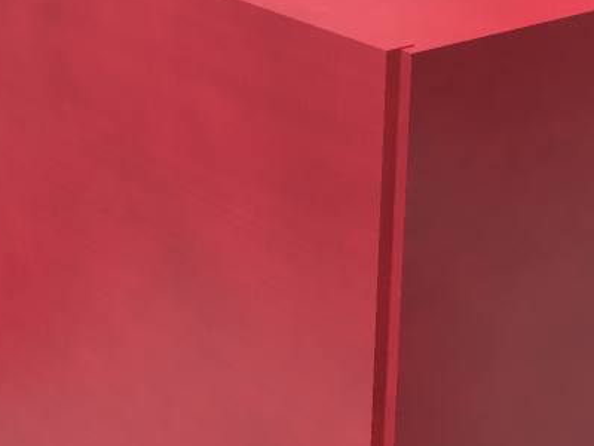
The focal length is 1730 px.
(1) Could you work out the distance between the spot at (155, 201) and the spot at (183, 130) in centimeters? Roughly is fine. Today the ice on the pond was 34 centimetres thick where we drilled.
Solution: The vector from the spot at (155, 201) to the spot at (183, 130) has a length of 3 centimetres.
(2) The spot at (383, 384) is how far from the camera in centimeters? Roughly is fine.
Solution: The spot at (383, 384) has a depth from the camera of 40 centimetres.
